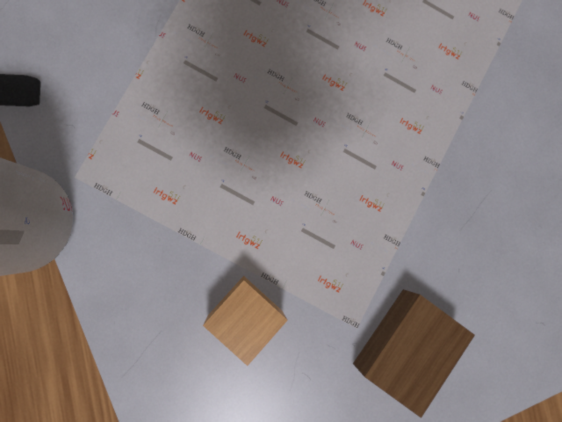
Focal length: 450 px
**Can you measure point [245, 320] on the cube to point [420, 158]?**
approx. 16.2 centimeters

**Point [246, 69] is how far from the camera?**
approx. 30.3 centimeters

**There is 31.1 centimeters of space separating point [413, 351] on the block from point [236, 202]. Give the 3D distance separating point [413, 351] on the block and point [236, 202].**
31.1 centimeters

